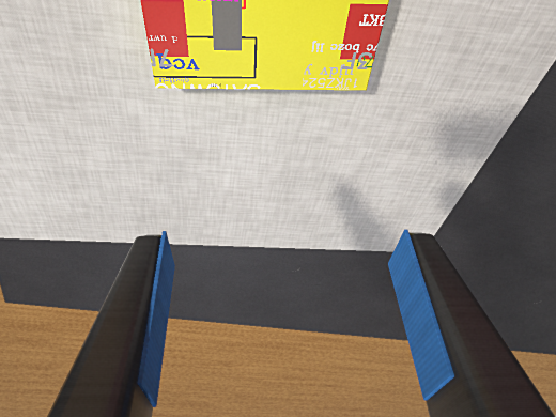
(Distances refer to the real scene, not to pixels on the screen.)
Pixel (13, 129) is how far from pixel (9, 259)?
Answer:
150 mm
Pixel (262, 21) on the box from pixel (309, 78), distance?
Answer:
39 mm
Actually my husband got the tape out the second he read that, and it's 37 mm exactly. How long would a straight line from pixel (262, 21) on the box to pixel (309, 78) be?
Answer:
37 mm
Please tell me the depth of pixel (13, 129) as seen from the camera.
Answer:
235 mm
